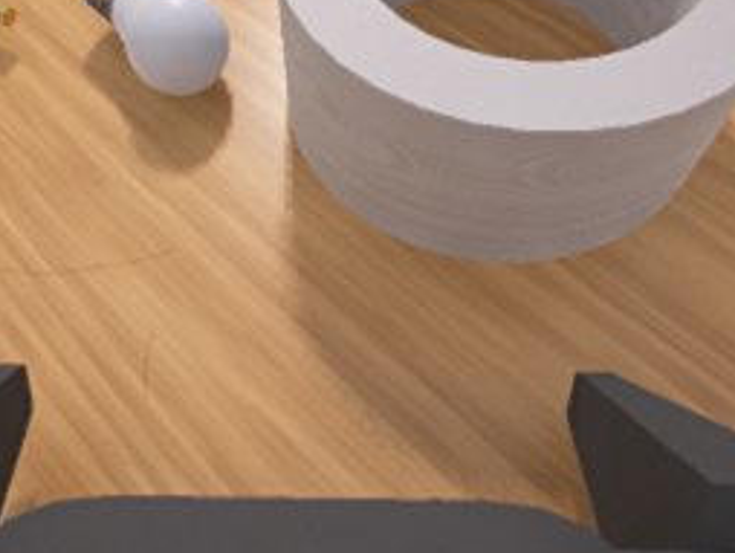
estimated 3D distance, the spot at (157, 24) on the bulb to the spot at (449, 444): 12 centimetres.
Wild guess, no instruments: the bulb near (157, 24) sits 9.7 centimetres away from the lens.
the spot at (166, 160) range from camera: 18.8 centimetres.
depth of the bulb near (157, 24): 17.6 centimetres.
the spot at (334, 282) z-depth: 17.3 centimetres.
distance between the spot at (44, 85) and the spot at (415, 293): 12 centimetres.
